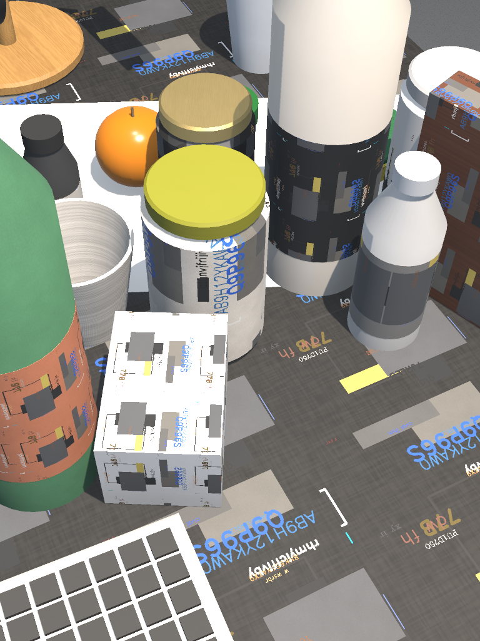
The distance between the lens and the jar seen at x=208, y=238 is 55.7 centimetres.
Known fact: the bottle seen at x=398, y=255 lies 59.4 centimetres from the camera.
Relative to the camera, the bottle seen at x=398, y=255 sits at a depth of 59.4 centimetres.
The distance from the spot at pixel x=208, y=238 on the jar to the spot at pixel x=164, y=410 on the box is 11.2 centimetres.
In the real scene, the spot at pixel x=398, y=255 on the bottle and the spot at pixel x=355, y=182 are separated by 6.5 centimetres, point to point.
